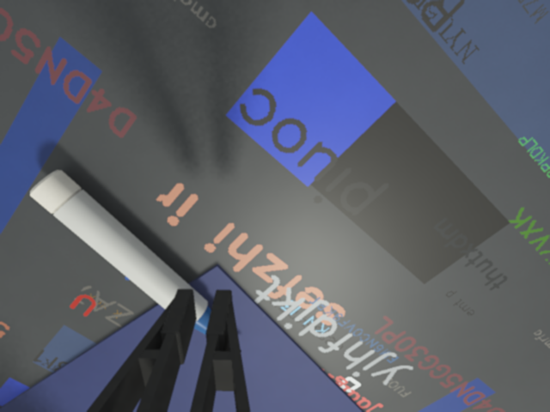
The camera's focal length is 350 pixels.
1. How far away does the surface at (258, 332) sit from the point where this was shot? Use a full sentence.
The surface at (258, 332) sits 191 millimetres from the camera.
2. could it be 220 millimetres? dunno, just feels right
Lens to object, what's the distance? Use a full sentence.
The surface at (258, 332) is at a depth of 191 millimetres.
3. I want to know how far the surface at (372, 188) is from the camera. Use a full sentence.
The camera sees the surface at (372, 188) at a depth of 154 millimetres.
